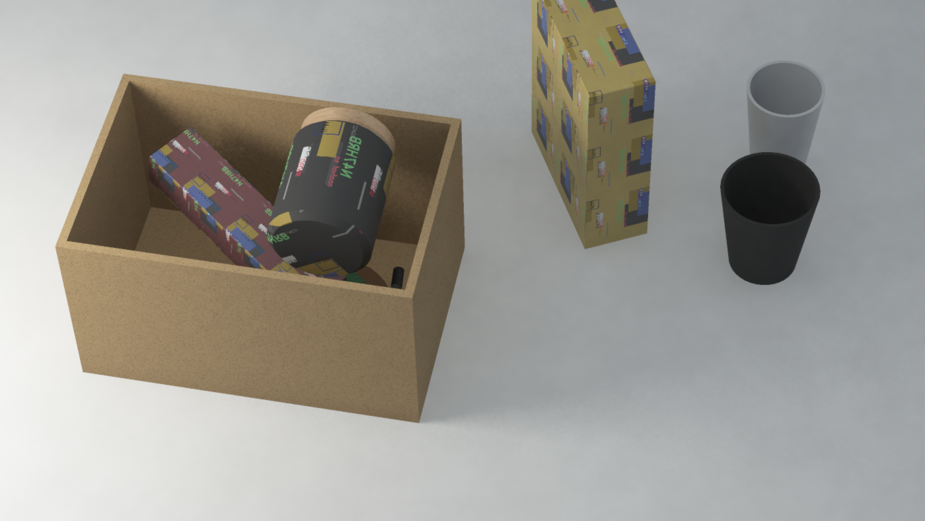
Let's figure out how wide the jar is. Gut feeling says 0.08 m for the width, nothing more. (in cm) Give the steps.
Distance from the camera ≈ 210.7 cm
Opposite edges: (282, 178), (384, 205)
Size in pixels = √((384 − 282)² + (205 − 178)²) = 106 px
Focal length ≈ 2540 px
True size = distance from the camera × size in pixels ÷ focal length = 210.7 × 106 ÷ 2540 = 8.8 cm
